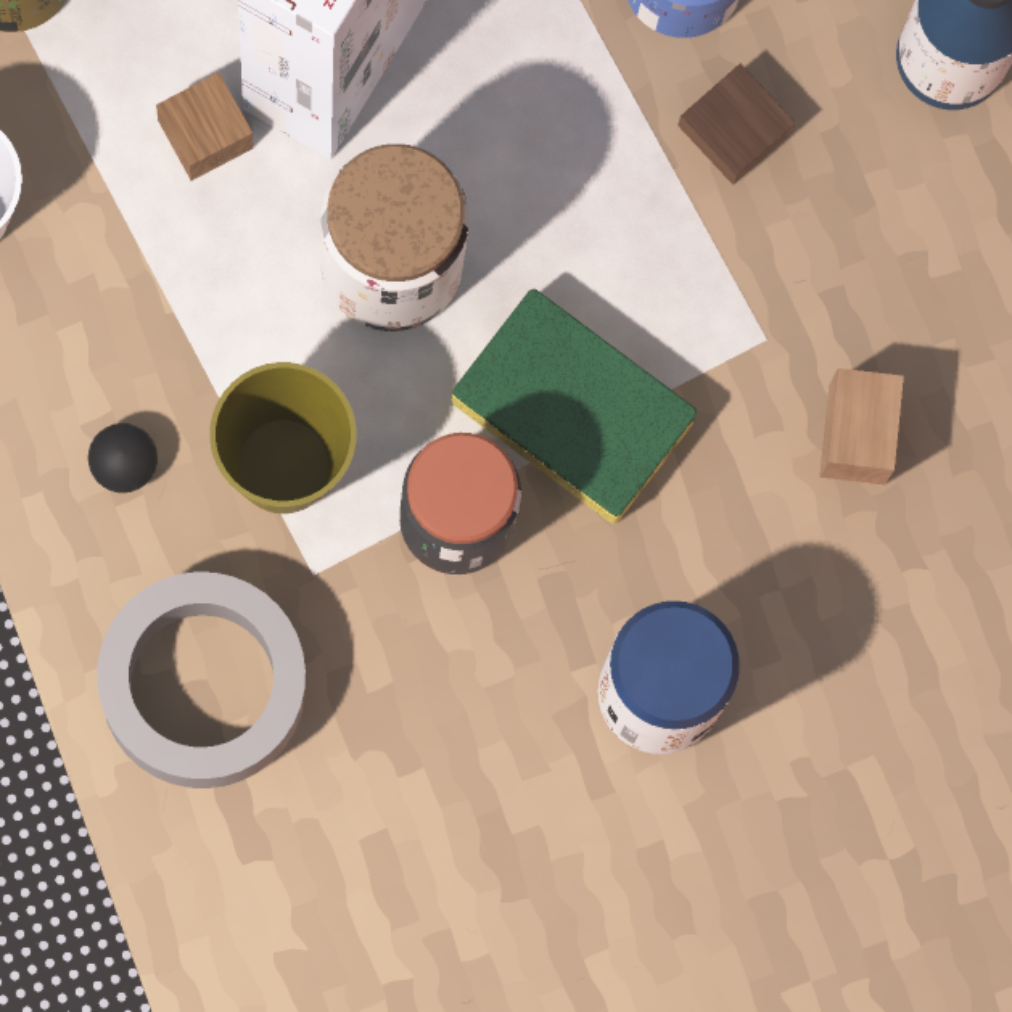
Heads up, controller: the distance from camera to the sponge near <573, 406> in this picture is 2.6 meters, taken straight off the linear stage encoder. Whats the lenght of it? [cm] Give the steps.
Distance from the camera = 260.0 cm, as given
Opposite edges: (489, 342), (656, 468)
Span in pixels = sqrt((656 - 489)^2 + (468 - 342)^2) = 209 px
Focal length ≈ 5340 px
True span = distance from the camera * span in pixels / focal length = 260.0 * 209 / 5340 = 10.2 cm
